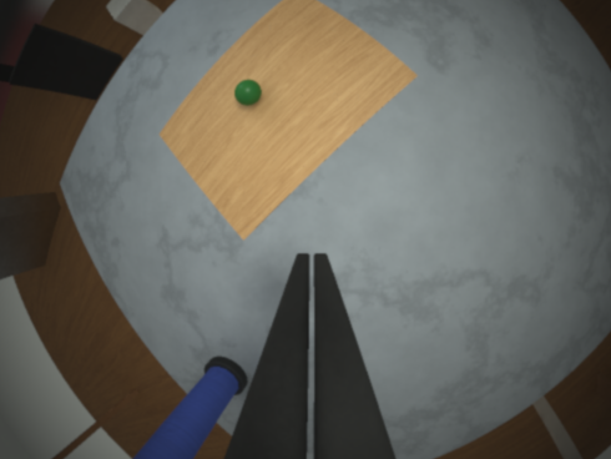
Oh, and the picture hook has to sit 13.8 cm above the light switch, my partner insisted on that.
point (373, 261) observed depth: 35.2 cm.
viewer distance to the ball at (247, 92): 31.5 cm.
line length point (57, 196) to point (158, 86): 198.3 cm.
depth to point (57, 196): 139.5 cm.
